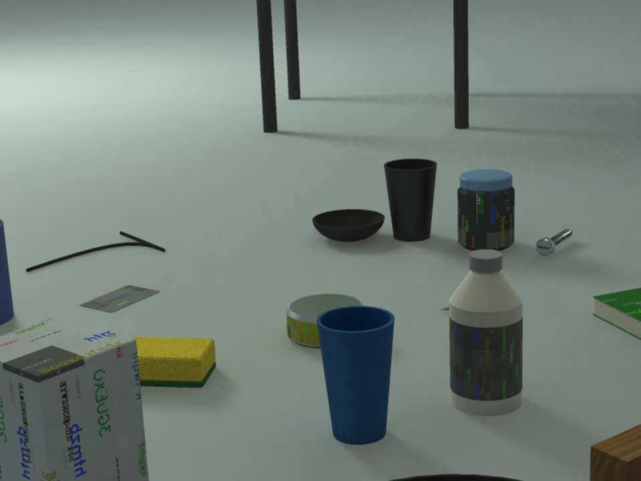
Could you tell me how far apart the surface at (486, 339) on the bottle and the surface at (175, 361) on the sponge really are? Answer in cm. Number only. 31.1
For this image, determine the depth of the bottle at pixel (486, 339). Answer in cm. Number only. 109.1
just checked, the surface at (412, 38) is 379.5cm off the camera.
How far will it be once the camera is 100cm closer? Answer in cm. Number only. 279.5
